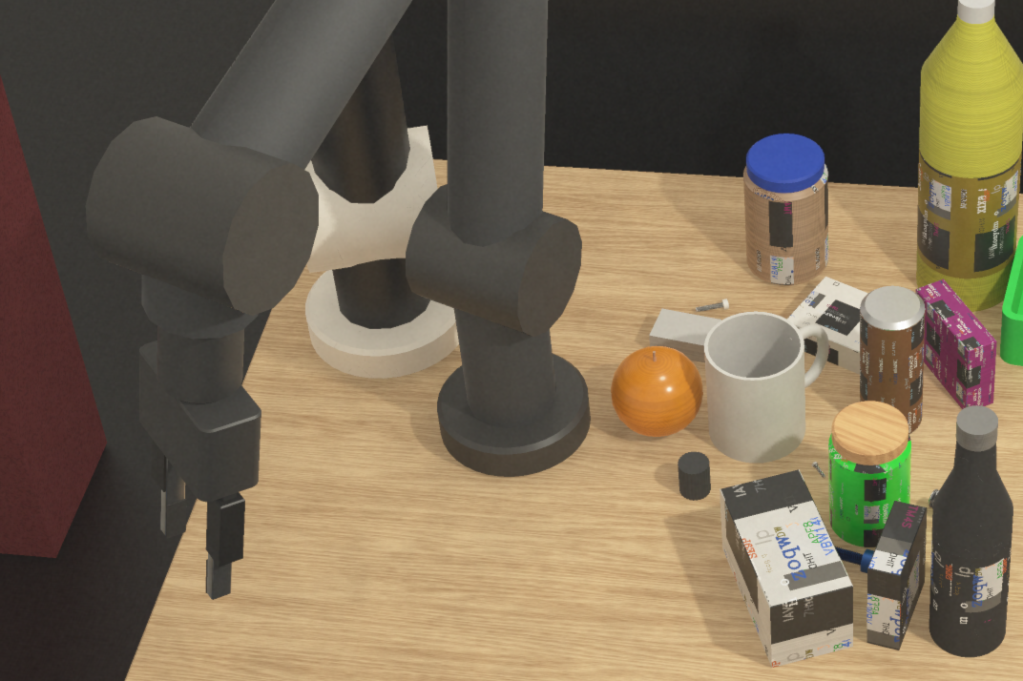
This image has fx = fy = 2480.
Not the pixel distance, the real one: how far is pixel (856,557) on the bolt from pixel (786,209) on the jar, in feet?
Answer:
1.1 feet
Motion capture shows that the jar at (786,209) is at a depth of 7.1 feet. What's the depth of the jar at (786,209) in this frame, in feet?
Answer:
7.1 feet
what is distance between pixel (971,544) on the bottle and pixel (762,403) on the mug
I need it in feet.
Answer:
0.9 feet
